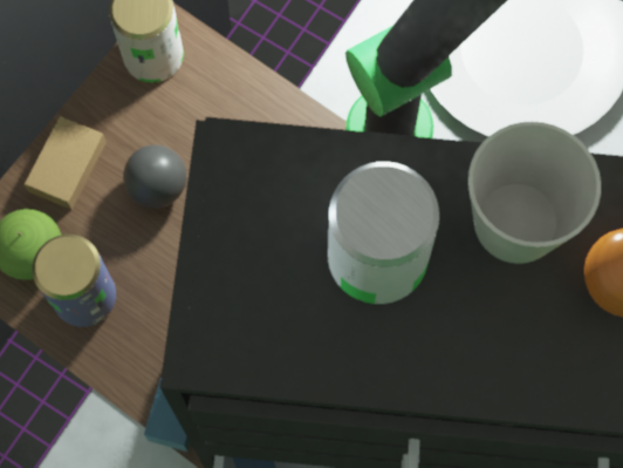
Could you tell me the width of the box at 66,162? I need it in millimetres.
55
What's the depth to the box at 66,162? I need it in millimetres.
1508
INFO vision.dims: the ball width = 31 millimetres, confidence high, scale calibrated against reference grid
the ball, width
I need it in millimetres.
31
